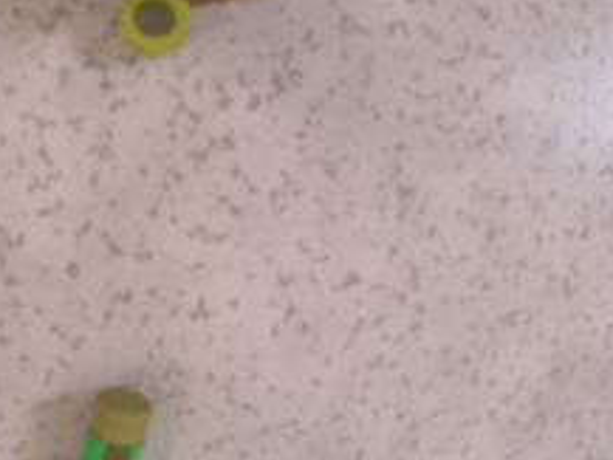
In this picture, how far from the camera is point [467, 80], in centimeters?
18.2 centimetres

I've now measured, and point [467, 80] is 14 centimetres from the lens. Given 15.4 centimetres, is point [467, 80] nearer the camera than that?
yes

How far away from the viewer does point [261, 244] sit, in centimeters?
12.8 centimetres

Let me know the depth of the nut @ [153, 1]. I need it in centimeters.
11 centimetres

